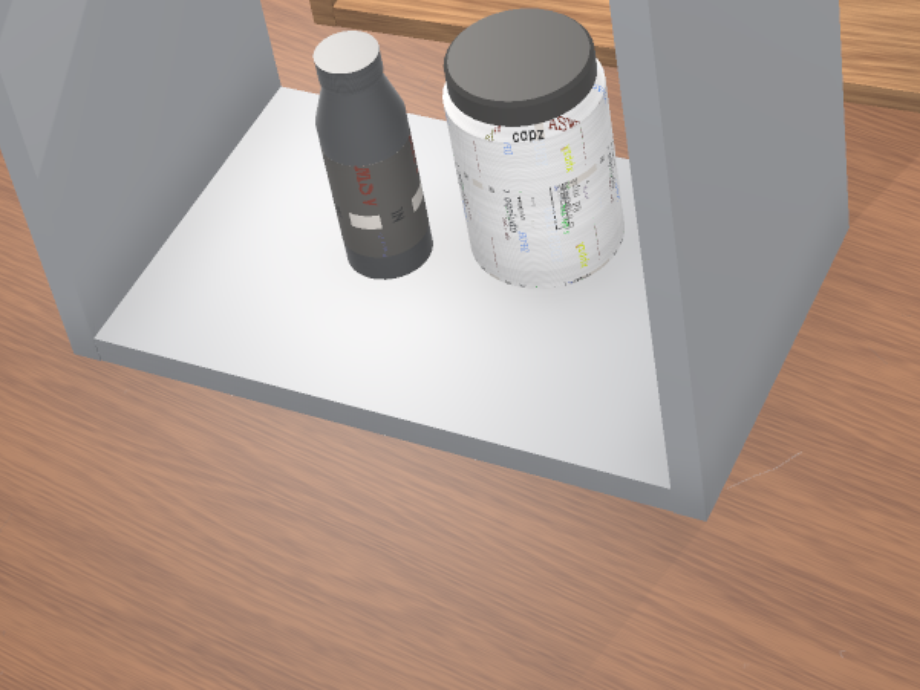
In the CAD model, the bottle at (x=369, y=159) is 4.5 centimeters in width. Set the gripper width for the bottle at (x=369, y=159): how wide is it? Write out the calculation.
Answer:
Actual size ≈ 4.5 cm (your figure)
So the width is 4.5 cm.
